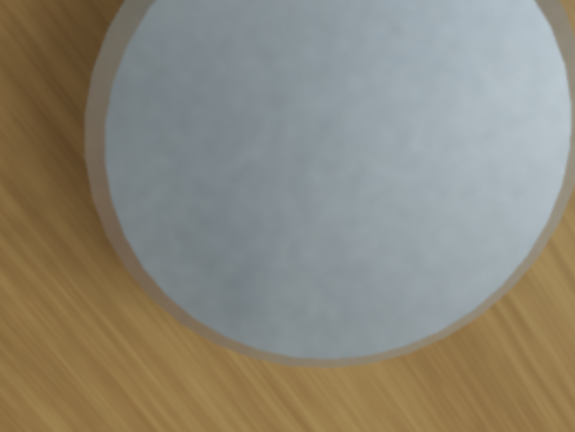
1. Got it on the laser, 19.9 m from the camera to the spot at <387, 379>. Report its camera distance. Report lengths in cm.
That 19.9 m doesn't fit this picture. I'd estimate 19.9 centimeters.
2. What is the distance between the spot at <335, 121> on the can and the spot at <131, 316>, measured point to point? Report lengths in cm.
7.4 centimeters
